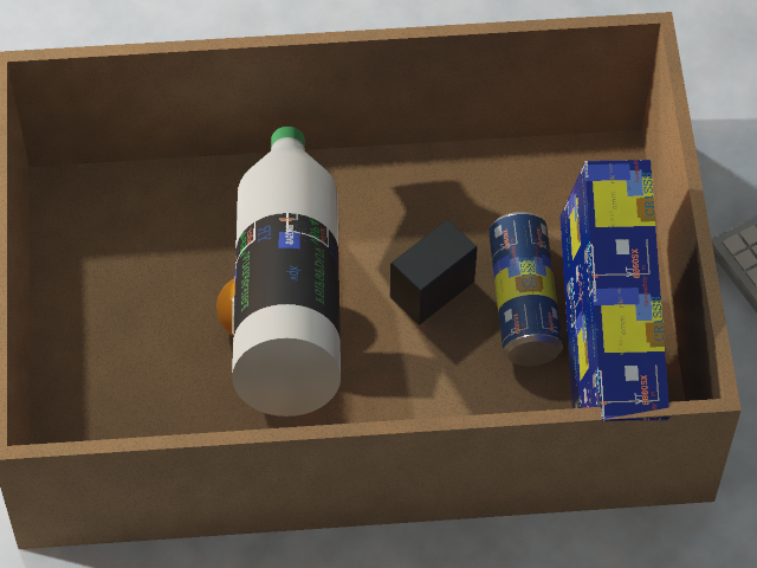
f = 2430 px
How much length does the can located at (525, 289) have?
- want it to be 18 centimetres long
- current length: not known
about 14 centimetres

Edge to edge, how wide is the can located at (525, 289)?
about 5 centimetres

